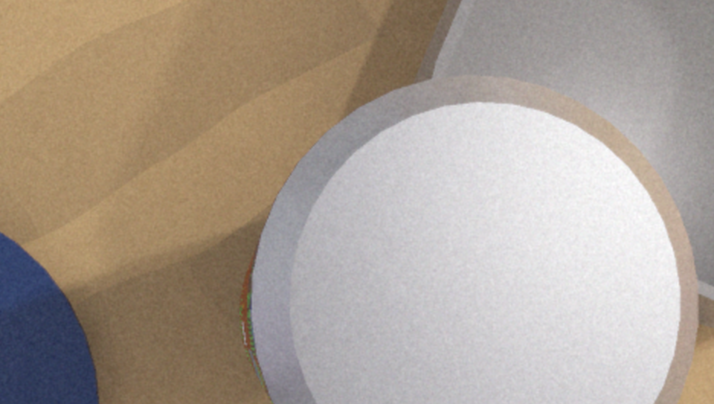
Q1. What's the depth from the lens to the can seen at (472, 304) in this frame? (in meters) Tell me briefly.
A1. Close to 0.128 meters.

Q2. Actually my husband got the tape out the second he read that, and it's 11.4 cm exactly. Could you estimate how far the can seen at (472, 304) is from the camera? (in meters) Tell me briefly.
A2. Based on your figure, 0.114 meters.

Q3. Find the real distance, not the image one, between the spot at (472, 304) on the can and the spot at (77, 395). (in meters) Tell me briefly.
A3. Straight line: 0.127 meters.

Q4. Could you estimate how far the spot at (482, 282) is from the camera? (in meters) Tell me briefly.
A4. 0.114 meters from the camera.

